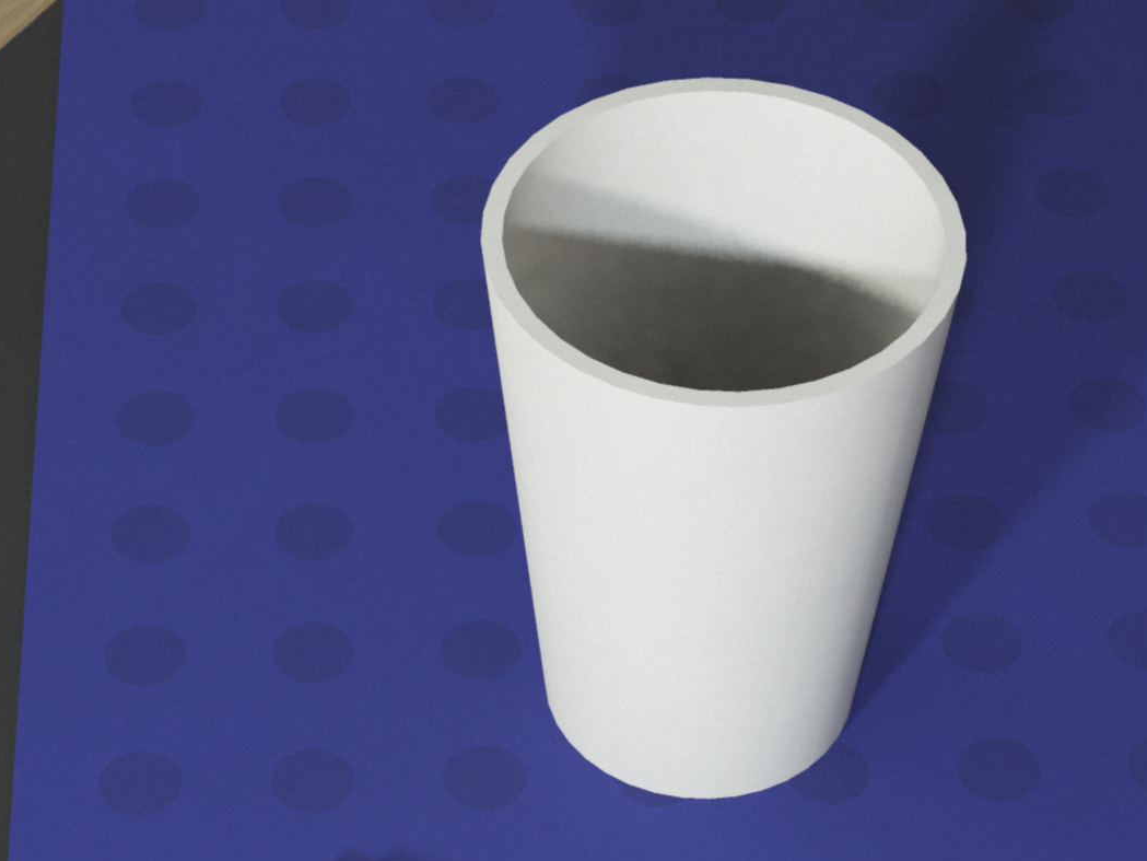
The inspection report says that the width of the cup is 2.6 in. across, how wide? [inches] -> 2.6 in
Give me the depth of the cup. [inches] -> ~27.1 in
